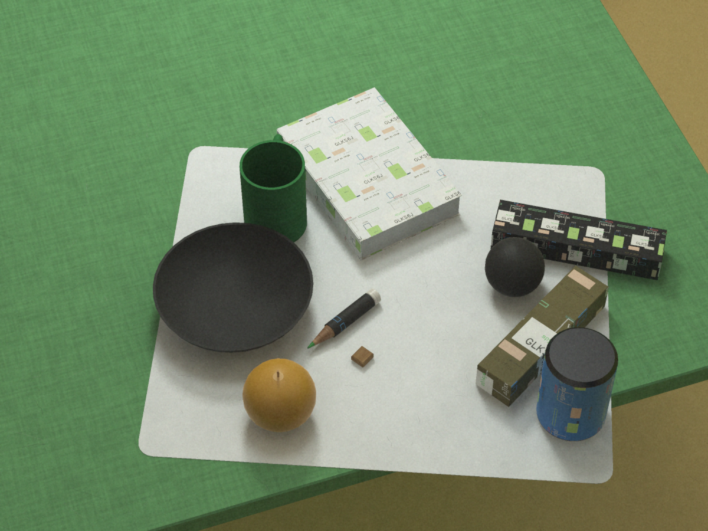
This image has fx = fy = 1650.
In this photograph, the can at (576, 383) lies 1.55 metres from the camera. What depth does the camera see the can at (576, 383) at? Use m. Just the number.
1.55
